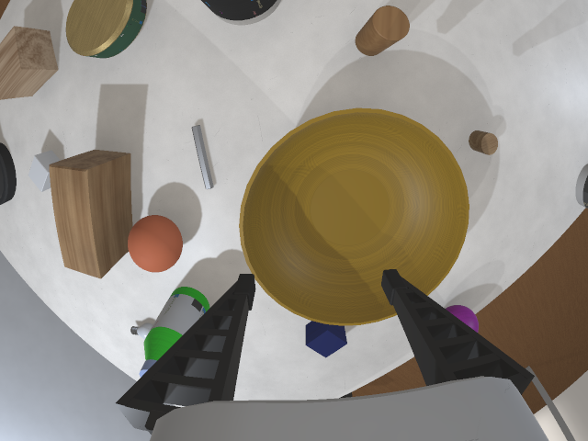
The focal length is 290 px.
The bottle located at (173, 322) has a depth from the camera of 25.6 centimetres.
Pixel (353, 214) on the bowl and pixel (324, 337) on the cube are 13.8 centimetres apart.
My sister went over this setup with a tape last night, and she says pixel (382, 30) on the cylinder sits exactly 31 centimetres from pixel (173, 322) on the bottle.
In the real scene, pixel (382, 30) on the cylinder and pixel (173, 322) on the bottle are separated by 31 centimetres, point to point.
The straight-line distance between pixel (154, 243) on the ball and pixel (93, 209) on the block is 6.5 centimetres.
